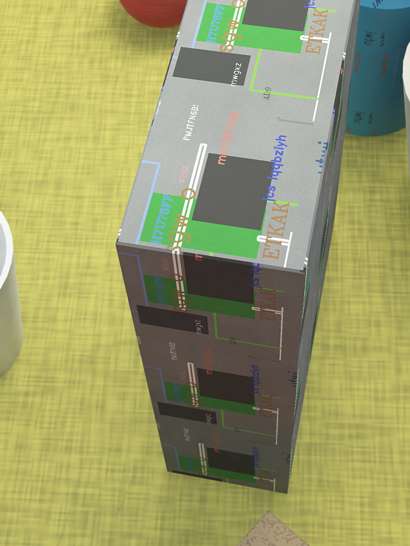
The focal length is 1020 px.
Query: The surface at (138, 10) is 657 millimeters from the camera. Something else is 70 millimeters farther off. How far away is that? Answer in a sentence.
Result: That would be 727 millimeters.
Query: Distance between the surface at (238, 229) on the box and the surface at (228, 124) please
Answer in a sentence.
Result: I get 44 millimeters.
